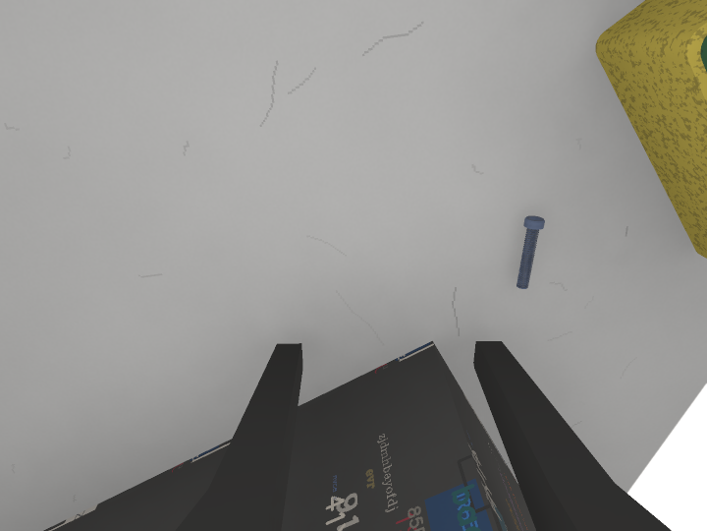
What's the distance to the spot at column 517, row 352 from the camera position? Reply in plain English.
It's about 13.3 cm away.

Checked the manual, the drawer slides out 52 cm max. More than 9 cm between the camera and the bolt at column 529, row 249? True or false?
True.

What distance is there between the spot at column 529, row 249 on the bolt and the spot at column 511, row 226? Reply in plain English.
They're about 0.7 cm apart.

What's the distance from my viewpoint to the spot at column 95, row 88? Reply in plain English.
Looks like 10 cm.

